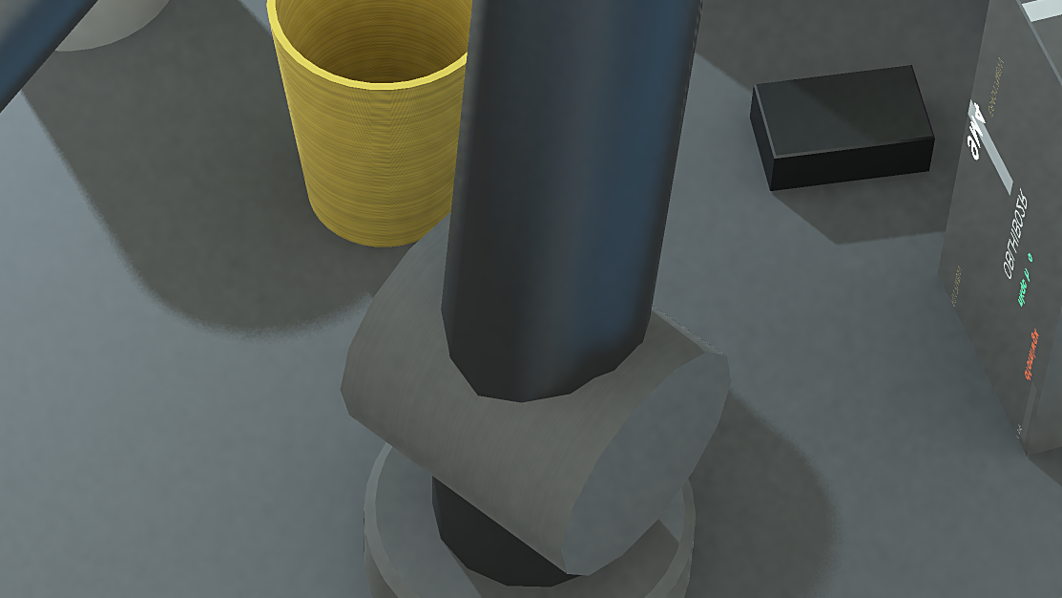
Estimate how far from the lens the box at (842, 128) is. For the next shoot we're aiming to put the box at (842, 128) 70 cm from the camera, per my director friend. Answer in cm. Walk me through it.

Real size: about 6.5 cm
Edge pixels: (756, 138), (928, 117)
Apparent size = sqrt((928 - 756)^2 + (138 - 117)^2) = 173 px
Focal length: about 3760 px
Distance = focal length * real size / apparent size = 3760 * 6.5 / 173 = 141.3 cm
